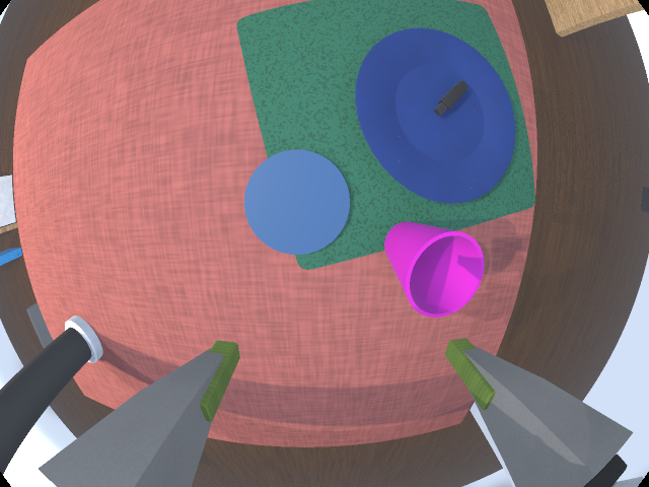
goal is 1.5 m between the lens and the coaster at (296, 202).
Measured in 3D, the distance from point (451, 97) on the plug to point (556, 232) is 1.47 m.
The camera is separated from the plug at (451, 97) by 0.193 m.
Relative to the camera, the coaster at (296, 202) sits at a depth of 0.228 m.
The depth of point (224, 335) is 0.27 m.
